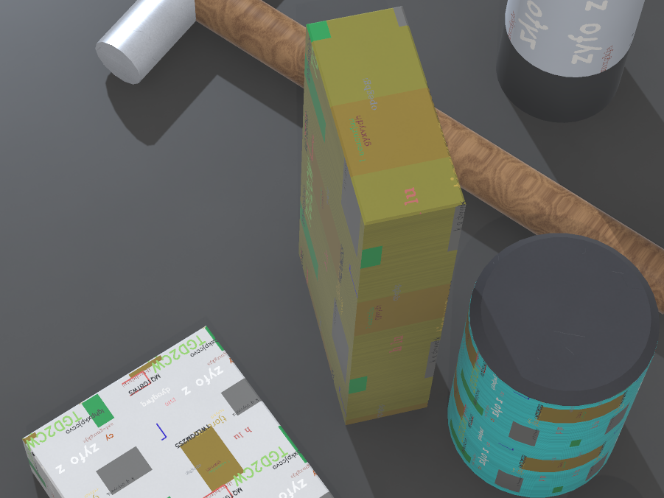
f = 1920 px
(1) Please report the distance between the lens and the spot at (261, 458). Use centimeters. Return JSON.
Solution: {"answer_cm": 78.5}
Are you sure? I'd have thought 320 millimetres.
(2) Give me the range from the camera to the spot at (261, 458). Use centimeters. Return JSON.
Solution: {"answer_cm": 78.5}
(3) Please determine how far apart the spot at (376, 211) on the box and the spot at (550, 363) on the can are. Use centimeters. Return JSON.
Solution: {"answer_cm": 10.5}
